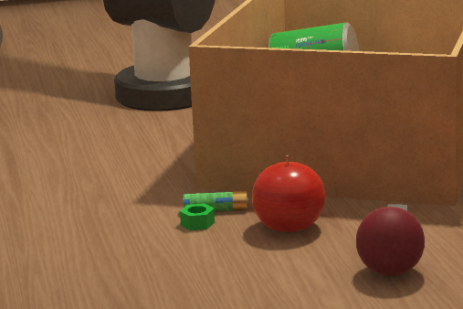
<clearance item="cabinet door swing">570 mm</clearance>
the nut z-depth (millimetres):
1341
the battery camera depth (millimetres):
1382
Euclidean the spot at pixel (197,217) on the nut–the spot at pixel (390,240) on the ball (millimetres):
246
